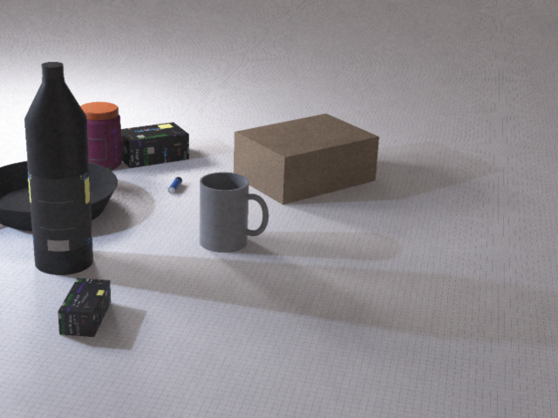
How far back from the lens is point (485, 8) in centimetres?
I'd estimate 333.4 centimetres.
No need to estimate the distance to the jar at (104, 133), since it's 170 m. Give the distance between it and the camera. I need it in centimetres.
About 173.7 centimetres, going by the photo. Is 170 m a typo?
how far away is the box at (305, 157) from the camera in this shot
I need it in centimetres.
165.3 centimetres.
